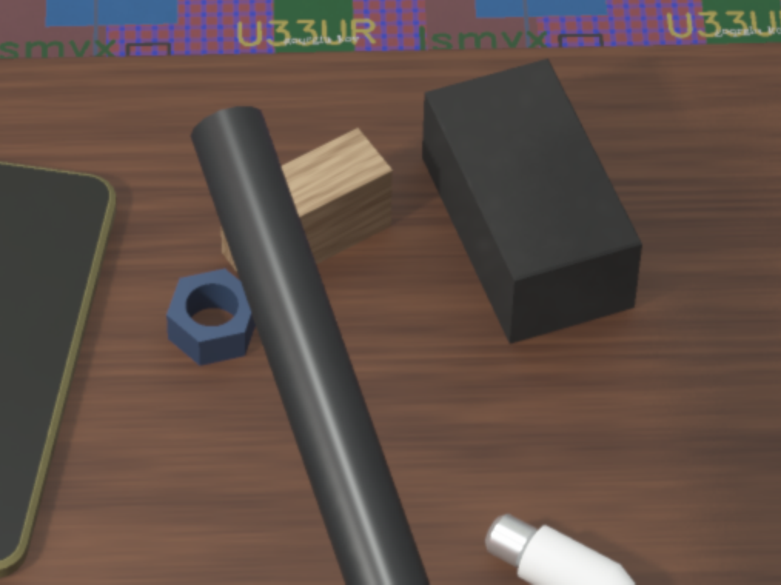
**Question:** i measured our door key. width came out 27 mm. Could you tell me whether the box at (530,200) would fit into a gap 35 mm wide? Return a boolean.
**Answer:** false

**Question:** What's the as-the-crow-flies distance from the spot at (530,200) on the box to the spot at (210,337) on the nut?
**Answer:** 110 mm

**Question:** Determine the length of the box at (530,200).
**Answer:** 87 mm

